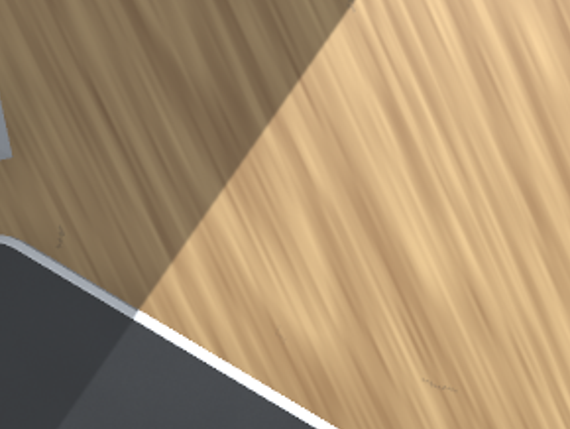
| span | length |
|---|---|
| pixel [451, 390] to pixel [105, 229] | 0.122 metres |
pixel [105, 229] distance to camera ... 0.171 metres
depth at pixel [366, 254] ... 0.187 metres
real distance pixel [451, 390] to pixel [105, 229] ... 0.122 metres
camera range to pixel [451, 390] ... 0.189 metres
